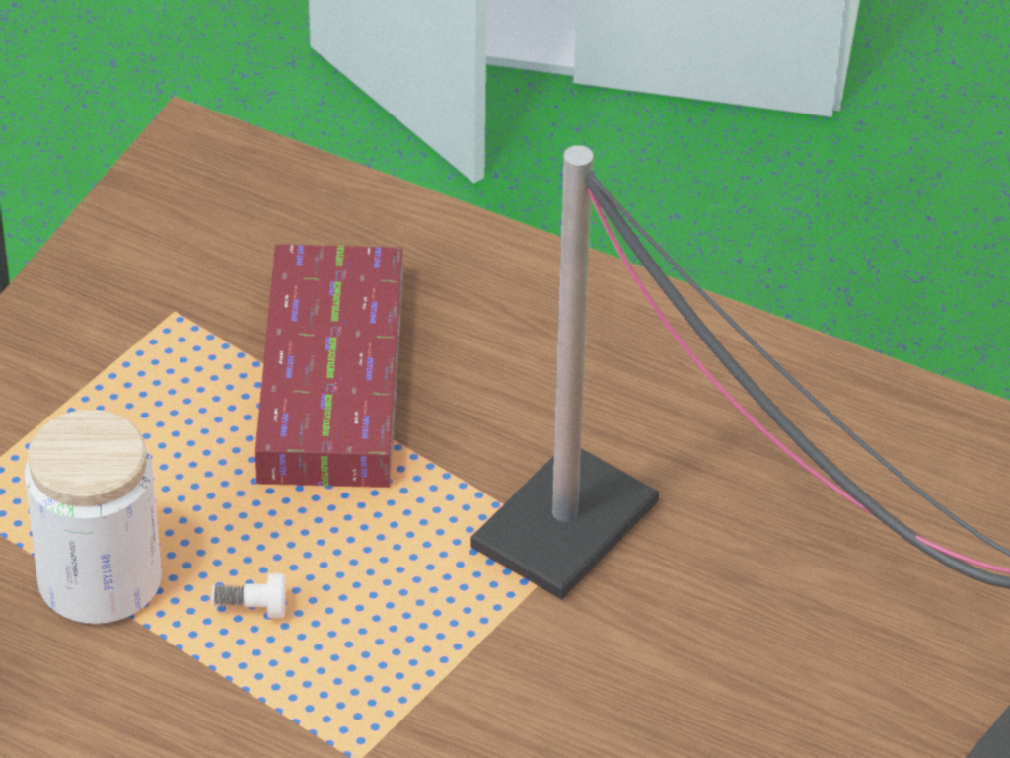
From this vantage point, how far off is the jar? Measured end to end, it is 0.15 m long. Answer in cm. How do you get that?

Actual size ≈ 15.0 cm (from the question)
Opposite edges: (83, 411), (101, 622)
Size in the image = √((101 - 83)² + (622 - 411)²) = 212 px
Focal length ≈ 3640 px
Distance = focal length × actual size / size in the image = 3640 × 15.0 / 212 = 257.5 cm
